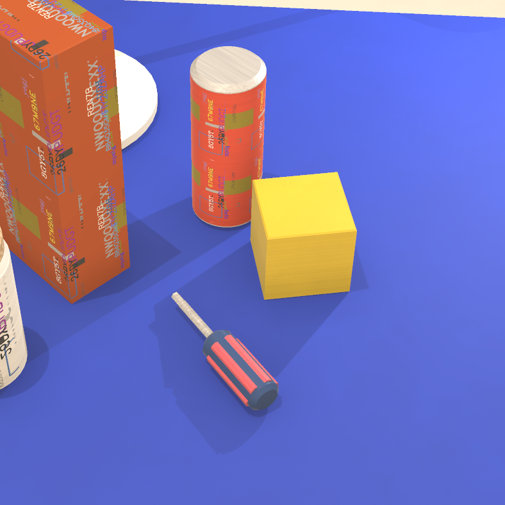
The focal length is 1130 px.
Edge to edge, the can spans 52 mm.
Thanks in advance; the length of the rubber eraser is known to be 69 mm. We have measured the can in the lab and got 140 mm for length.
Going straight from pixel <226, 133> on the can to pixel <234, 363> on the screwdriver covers 167 mm.
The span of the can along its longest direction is 140 mm.
